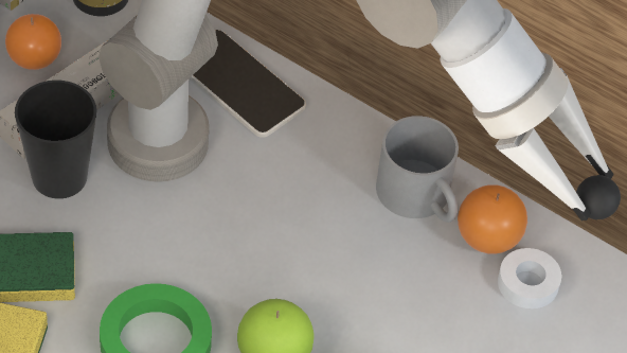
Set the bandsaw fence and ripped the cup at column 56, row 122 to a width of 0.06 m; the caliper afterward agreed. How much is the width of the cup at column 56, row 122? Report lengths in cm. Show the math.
True size = 6.0 cm (given)
Answer: 6.0 cm
